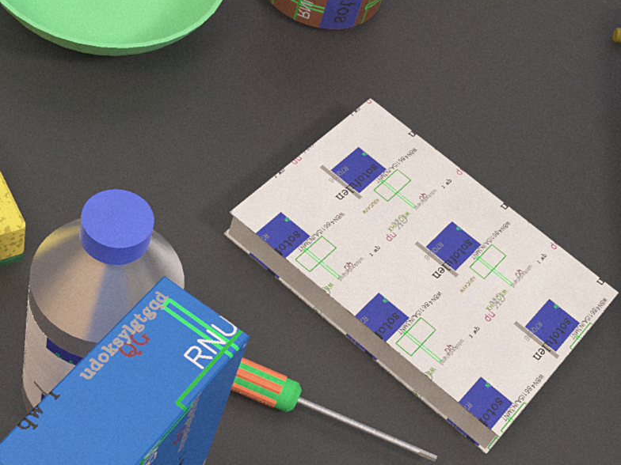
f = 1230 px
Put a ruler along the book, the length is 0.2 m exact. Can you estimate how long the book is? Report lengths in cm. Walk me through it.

Physical size = 20.0 cm (given)
There's nothing to calculate: the length is 20.0 cm.
